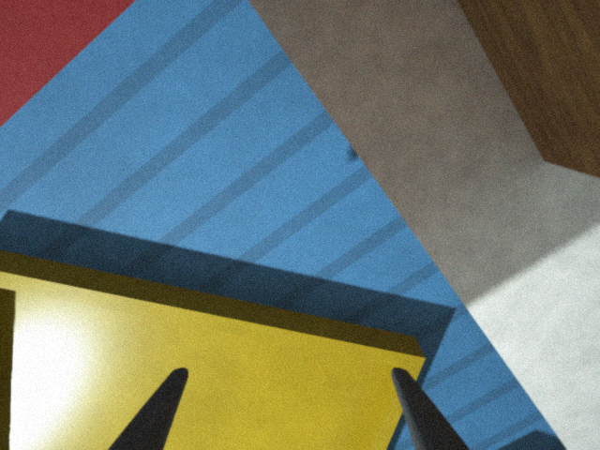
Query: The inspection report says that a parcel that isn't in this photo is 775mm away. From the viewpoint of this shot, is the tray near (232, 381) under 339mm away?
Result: Yep.
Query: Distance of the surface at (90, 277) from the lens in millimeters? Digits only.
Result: 184
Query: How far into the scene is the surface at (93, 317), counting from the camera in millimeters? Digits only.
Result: 196
